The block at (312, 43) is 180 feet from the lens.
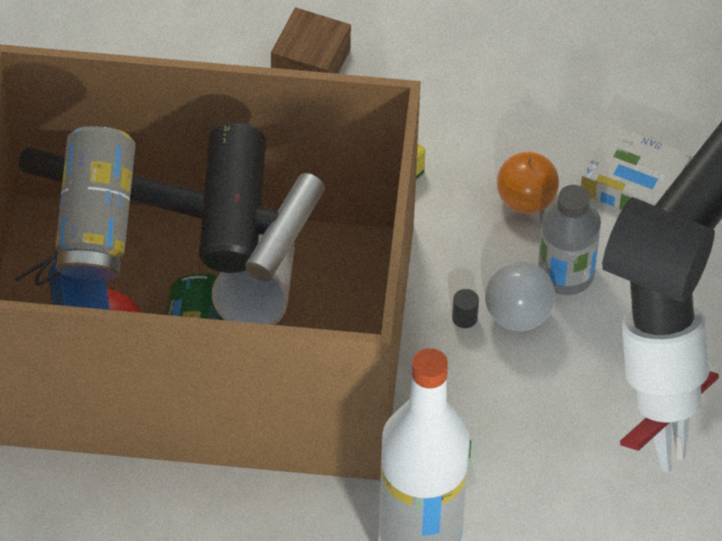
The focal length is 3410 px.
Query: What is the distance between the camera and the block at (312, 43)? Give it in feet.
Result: About 11.2 feet, going by the photo. Is 180 feet a typo?
